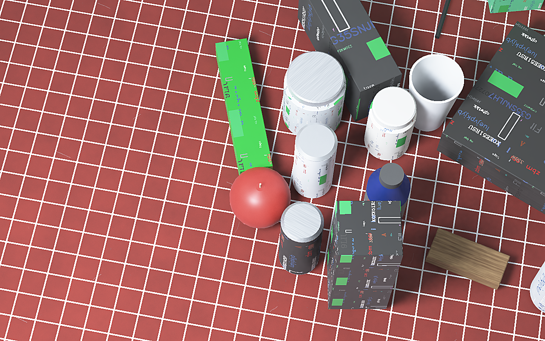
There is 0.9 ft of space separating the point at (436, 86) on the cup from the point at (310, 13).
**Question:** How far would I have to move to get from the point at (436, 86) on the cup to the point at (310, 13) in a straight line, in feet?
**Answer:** 0.9

